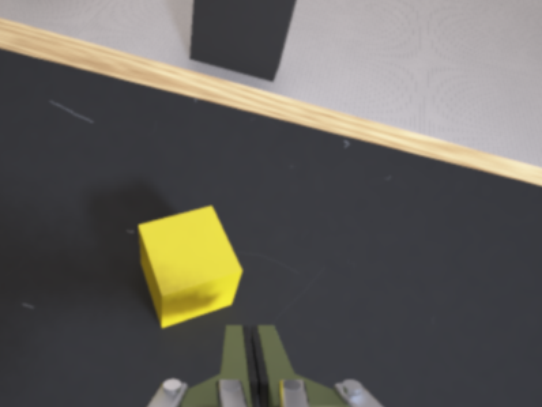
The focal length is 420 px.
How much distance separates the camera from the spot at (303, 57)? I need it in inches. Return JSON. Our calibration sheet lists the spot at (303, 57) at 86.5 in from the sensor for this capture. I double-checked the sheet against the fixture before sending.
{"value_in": 86.5}
